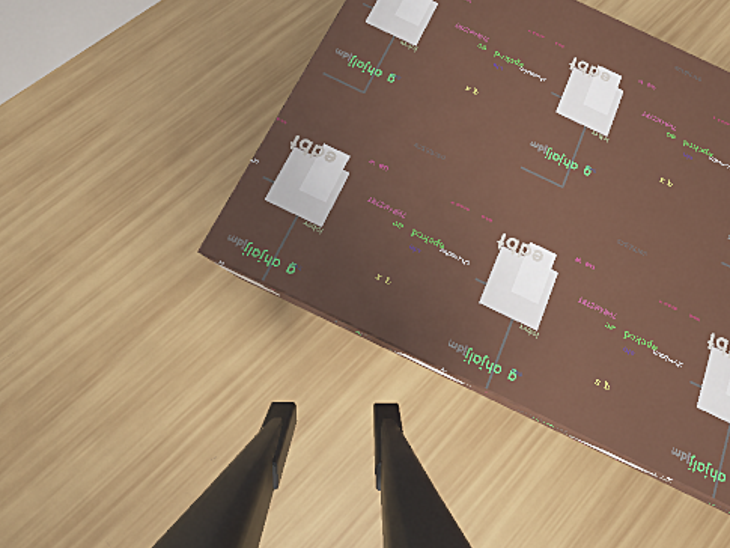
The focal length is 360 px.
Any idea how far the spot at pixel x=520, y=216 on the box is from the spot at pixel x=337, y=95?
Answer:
7.7 centimeters
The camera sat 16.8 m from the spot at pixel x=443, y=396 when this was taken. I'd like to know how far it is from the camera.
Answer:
About 16.8 centimeters, going by the photo. Is 16.8 m a typo?
